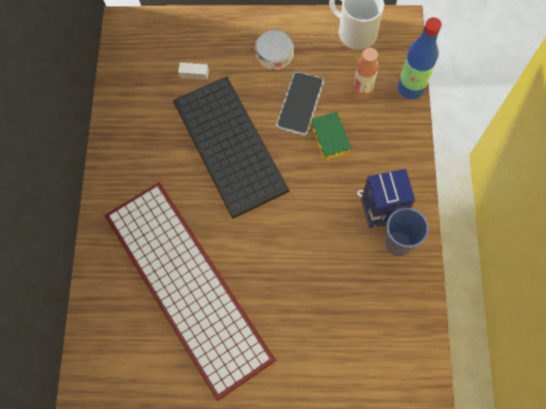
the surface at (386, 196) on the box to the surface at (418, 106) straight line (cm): 29.9
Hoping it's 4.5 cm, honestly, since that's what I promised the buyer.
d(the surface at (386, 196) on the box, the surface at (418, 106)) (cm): 29.9
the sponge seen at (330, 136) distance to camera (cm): 132.5
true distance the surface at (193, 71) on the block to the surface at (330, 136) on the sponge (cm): 33.6
